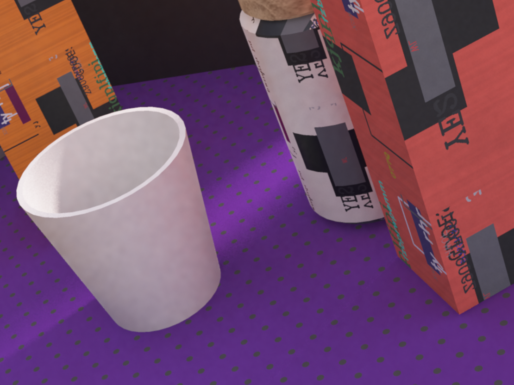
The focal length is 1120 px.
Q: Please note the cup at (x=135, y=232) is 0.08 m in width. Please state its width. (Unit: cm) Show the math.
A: Real size: about 8.0 cm (your figure)
So the width is 8.0 cm.
